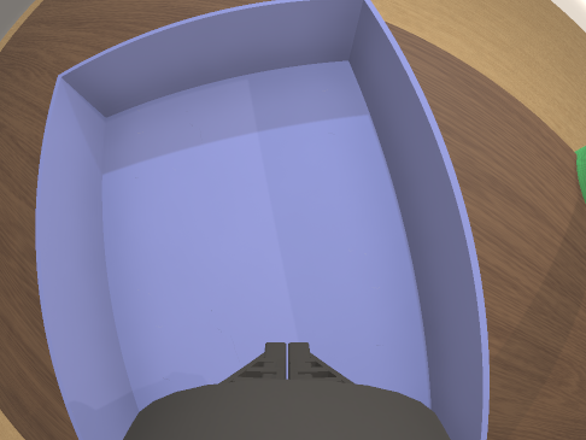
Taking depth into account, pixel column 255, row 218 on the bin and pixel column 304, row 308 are 2.4 in apart.
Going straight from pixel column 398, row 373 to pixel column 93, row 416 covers 7.3 in.
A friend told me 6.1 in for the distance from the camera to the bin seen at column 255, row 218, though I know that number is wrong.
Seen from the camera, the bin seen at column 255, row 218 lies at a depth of 6.5 in.
